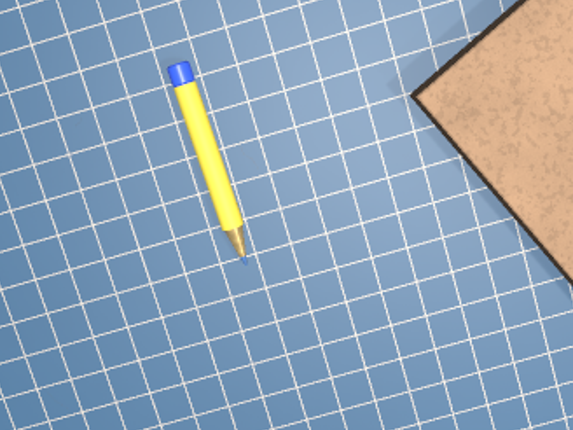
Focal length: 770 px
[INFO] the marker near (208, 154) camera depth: 39.1 centimeters
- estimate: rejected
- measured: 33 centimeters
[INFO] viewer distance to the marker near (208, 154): 33 centimeters
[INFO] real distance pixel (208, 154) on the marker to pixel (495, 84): 12.2 centimeters
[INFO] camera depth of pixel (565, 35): 30.9 centimeters
